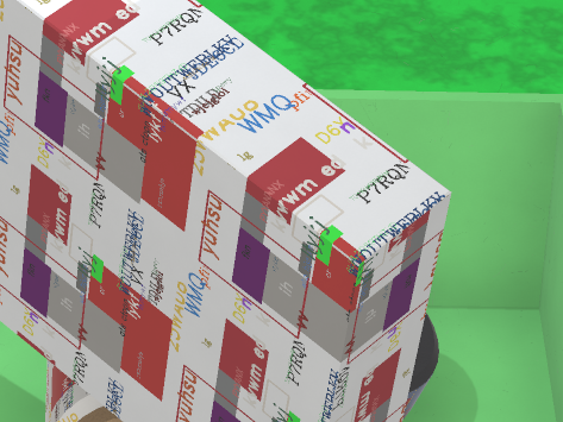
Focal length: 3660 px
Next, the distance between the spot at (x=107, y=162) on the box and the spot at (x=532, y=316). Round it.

0.4 m.

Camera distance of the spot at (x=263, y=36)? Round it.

3.3 m.

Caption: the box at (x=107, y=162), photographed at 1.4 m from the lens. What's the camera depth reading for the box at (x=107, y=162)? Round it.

1.4 m.

